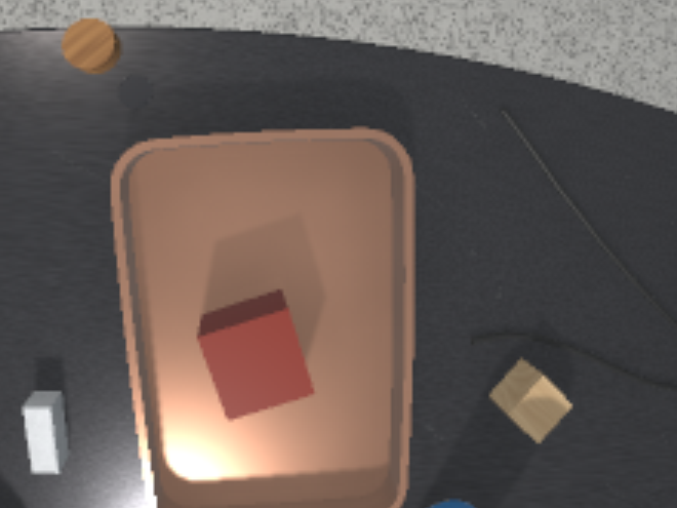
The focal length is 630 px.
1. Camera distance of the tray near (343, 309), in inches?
13.8
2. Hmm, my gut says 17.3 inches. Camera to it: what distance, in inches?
13.8
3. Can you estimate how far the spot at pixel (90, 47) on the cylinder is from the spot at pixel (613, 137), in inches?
11.9
